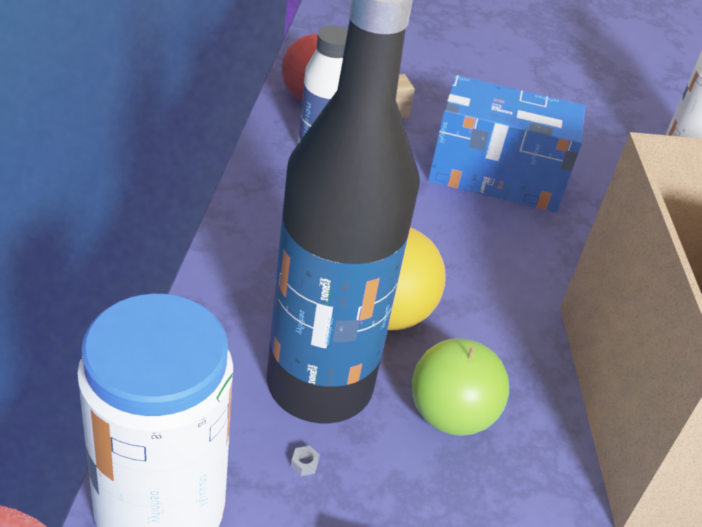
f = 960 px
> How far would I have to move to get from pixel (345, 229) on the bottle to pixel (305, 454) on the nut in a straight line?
The distance from pixel (345, 229) on the bottle to pixel (305, 454) on the nut is 0.17m.
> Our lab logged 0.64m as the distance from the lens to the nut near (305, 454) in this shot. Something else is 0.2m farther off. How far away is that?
That would be 0.84m.
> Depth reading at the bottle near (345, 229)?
The distance from the camera to the bottle near (345, 229) is 0.54m.
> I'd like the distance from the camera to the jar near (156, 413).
Along the camera's viewing axis, the jar near (156, 413) is 0.48m out.
